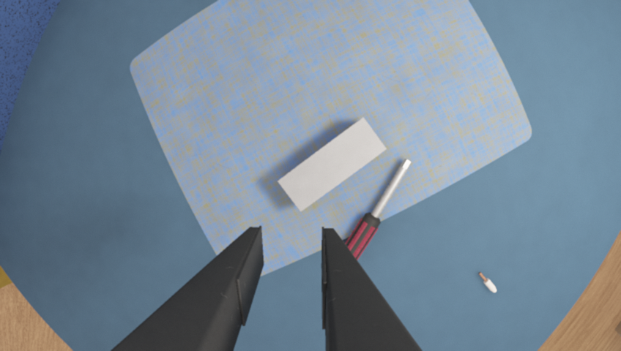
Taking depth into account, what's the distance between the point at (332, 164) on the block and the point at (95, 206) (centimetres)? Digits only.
35.5
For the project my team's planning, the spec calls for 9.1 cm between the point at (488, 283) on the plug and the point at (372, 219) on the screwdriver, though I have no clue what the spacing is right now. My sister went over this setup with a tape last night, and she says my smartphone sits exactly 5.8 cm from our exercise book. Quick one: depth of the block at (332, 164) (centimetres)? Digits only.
30.8
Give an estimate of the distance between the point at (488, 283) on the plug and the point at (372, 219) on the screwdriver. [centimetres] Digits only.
18.8
